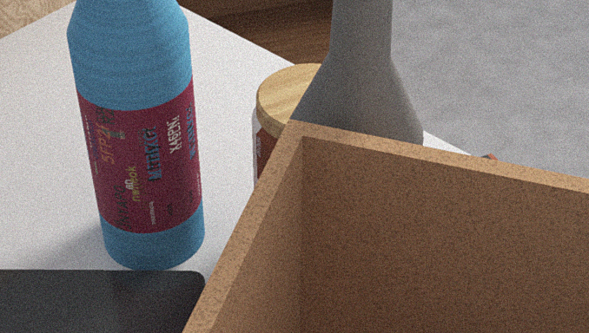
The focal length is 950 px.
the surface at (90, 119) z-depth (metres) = 0.614
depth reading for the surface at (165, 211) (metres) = 0.66
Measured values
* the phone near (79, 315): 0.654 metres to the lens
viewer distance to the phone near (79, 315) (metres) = 0.654
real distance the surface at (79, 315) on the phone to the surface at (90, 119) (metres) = 0.139
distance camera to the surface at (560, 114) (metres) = 2.081
